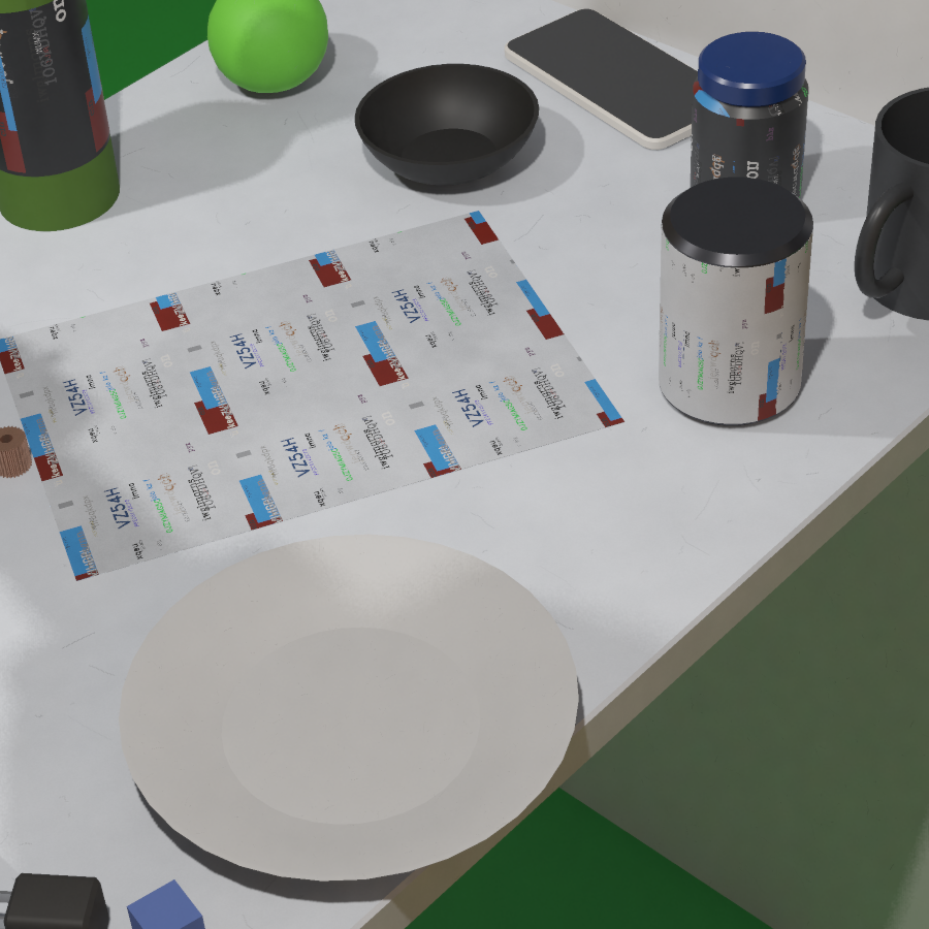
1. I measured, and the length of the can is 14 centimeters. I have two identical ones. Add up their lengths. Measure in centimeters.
28 centimeters.
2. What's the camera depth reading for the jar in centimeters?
130.6 centimeters.
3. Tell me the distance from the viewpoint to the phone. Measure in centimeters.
149.3 centimeters.
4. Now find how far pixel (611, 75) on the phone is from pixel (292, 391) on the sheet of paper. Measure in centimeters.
38.1 centimeters.
